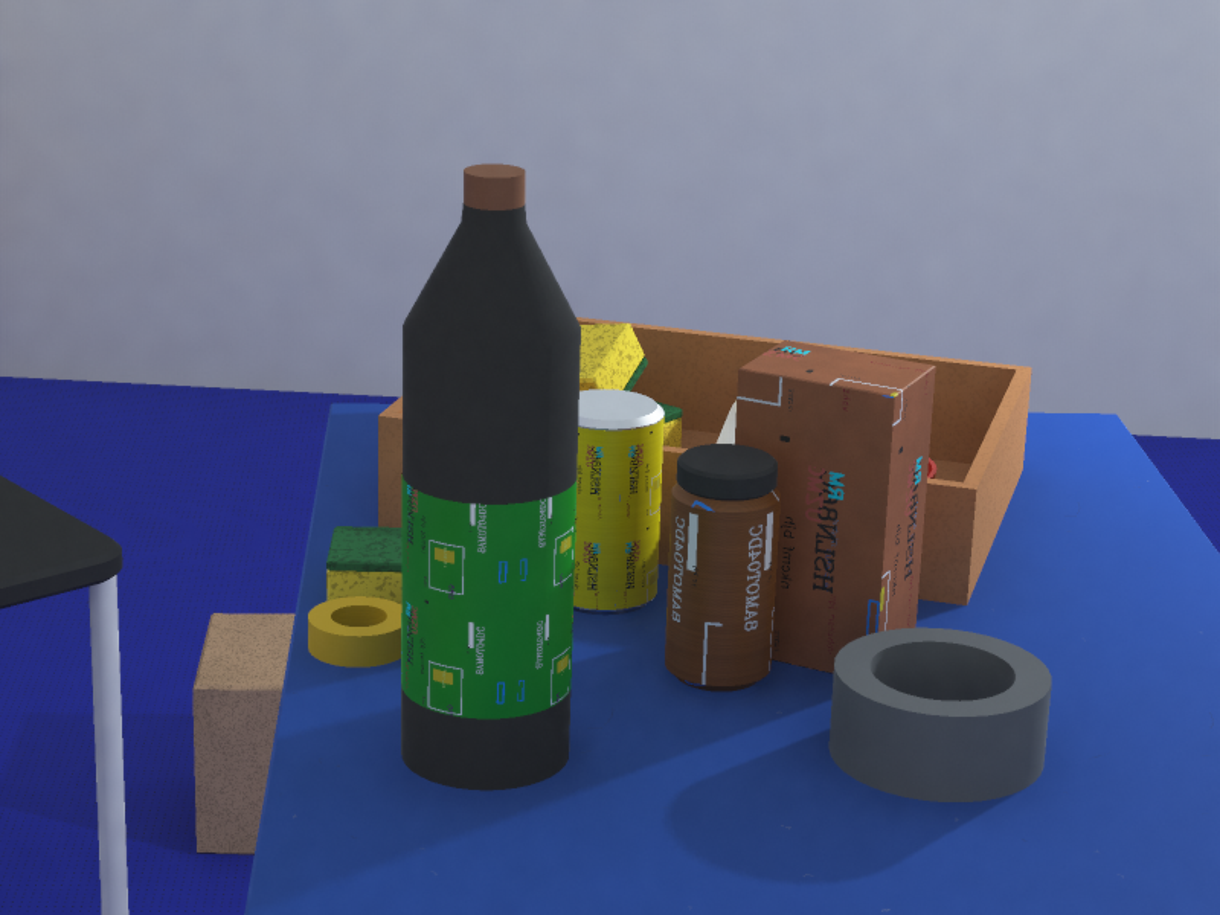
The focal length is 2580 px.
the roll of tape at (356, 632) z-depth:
1.4 m
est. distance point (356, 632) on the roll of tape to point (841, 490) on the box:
0.3 m
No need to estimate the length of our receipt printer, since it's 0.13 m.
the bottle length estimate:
0.3 m
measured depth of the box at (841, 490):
1.4 m
